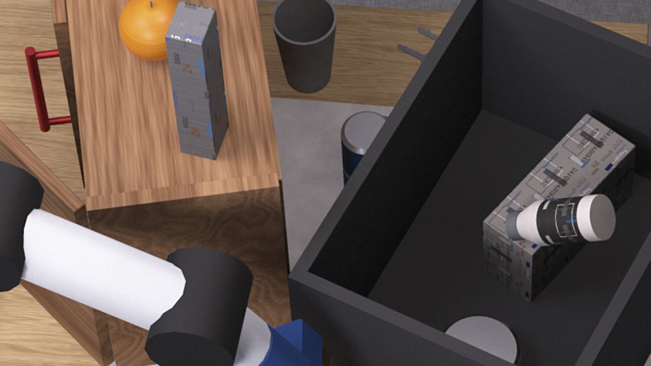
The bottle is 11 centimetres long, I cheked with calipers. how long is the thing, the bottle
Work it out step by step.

Real span = 11.0 cm (from the question)
There's nothing to calculate: the length is 11.0 cm.
